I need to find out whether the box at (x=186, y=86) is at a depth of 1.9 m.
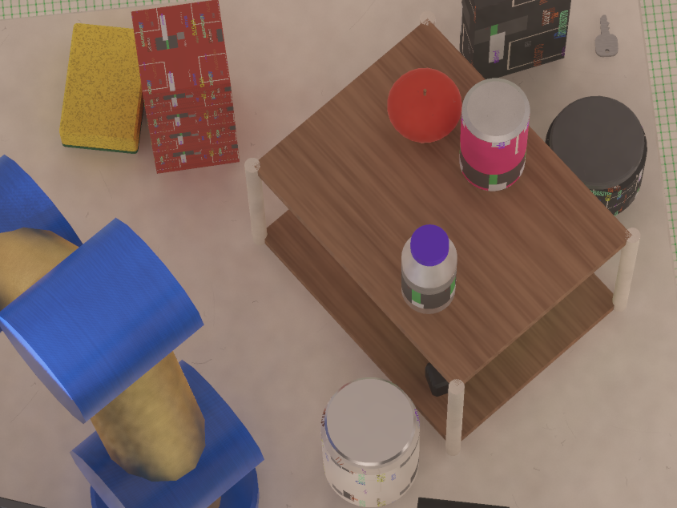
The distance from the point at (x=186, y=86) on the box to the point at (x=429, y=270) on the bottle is 0.3 m.
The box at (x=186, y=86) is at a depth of 3.4 m.
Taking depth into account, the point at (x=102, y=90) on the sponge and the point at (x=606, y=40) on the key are 0.4 m apart.
